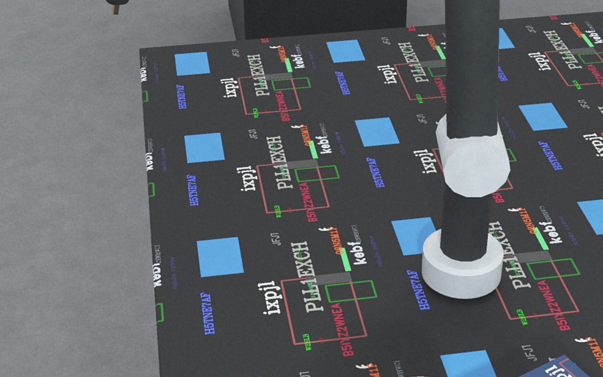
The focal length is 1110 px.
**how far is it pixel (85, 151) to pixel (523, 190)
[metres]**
1.933 meters

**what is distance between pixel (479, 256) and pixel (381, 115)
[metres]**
0.322 meters

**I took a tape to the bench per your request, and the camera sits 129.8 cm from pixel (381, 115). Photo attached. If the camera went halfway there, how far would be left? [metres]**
0.649 meters

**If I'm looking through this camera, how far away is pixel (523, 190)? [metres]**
1.171 meters

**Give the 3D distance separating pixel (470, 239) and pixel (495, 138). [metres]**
0.107 meters

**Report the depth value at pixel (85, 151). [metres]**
2.925 meters

